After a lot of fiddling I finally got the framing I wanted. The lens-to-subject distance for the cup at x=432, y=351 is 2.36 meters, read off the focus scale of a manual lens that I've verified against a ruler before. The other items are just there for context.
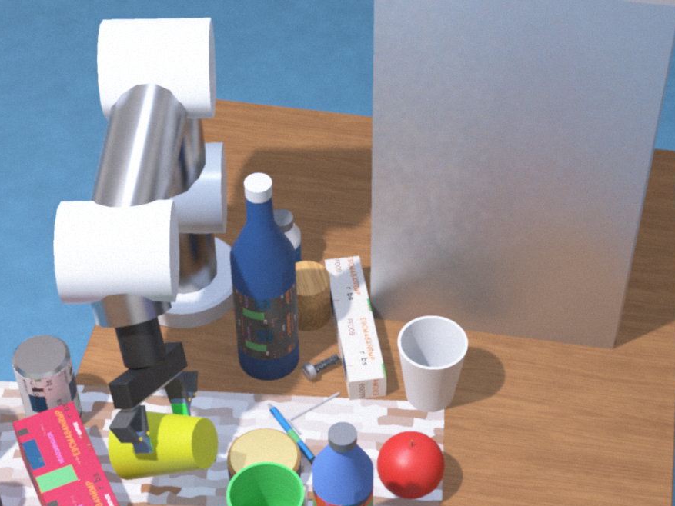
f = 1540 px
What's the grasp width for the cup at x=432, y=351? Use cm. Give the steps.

Depth = 236.0 cm, as given
Edge pixels: (401, 364), (462, 364)
Size in pixels = 462 - 401 = 61 px
Real size = depth * size in pixels / focal length = 236.0 * 61 / 1540 = 9.3 cm
